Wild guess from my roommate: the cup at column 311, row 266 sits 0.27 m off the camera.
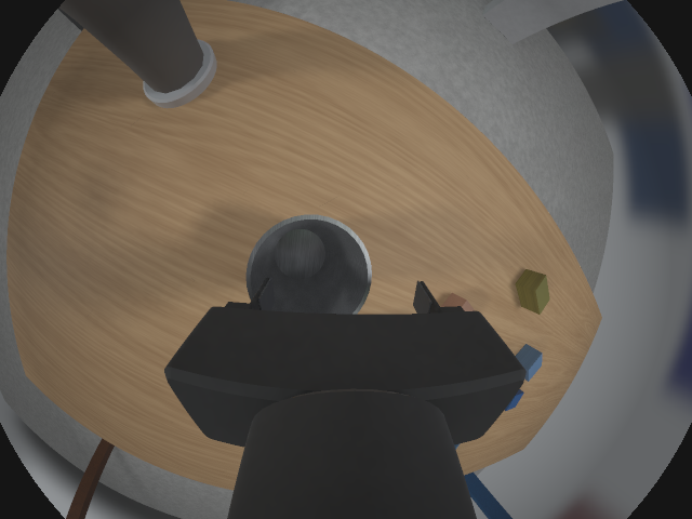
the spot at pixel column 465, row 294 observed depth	0.322 m.
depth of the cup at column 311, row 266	0.25 m.
